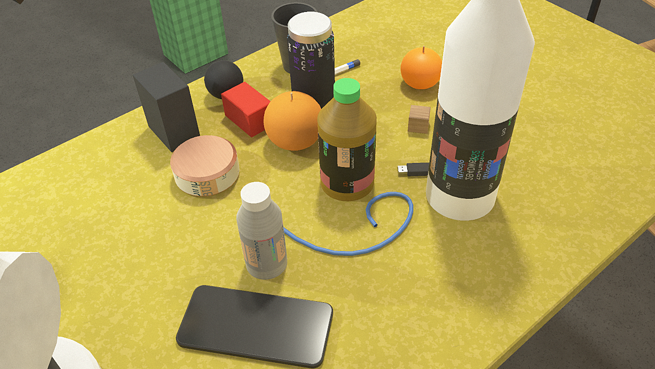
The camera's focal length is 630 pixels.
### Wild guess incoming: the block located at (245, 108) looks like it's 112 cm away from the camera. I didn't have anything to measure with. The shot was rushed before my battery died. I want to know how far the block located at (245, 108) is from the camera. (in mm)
864

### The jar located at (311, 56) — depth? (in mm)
824

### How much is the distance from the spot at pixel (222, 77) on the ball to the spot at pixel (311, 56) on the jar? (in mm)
151

